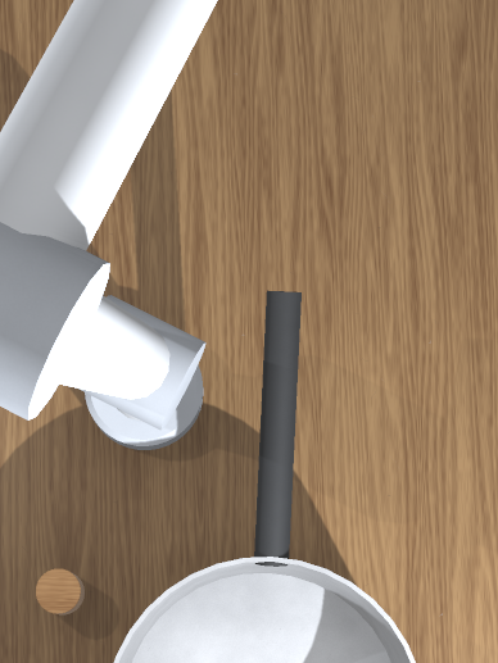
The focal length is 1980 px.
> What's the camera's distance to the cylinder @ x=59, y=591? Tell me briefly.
Roughly 1312 millimeters.
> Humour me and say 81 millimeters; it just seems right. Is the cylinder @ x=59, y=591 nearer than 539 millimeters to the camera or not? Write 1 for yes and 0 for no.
0
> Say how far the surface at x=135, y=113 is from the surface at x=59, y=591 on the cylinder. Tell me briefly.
Just about 666 millimeters.
